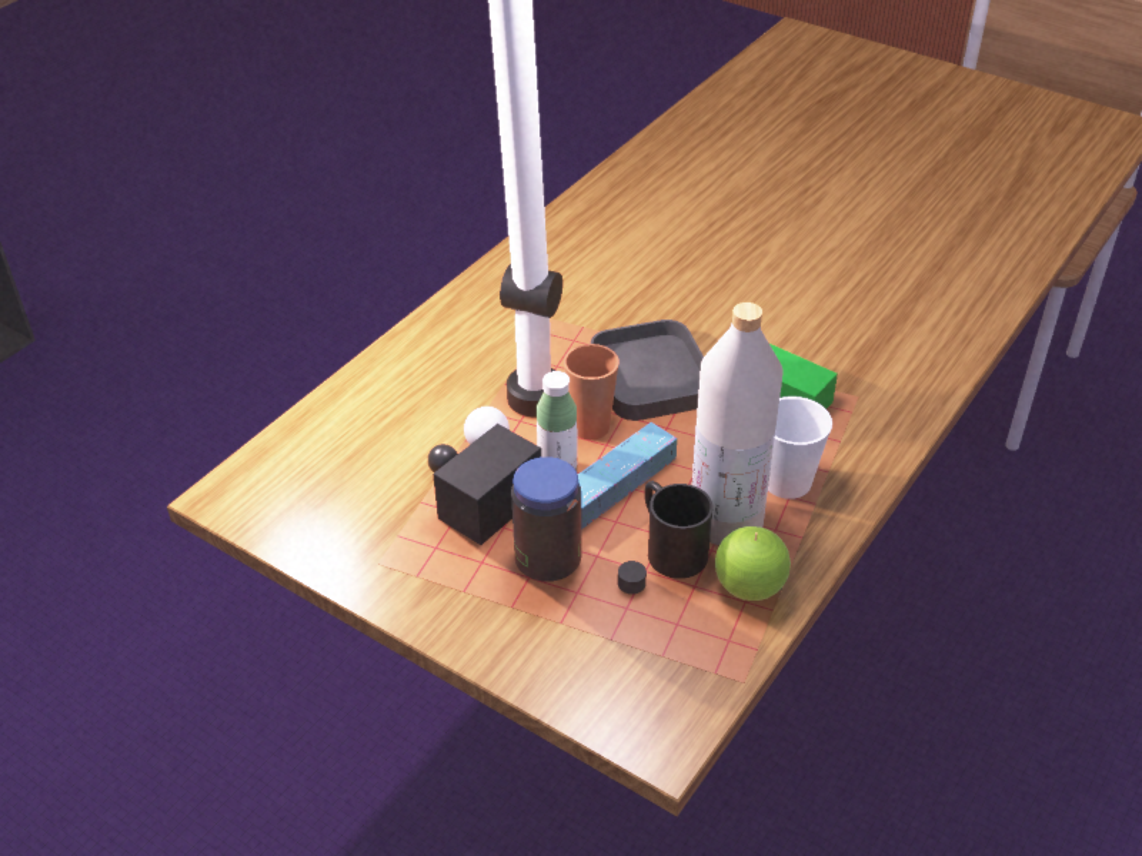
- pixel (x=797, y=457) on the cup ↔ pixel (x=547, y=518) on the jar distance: 0.32 m
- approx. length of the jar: 0.14 m
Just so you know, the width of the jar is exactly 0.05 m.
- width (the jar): 0.05 m
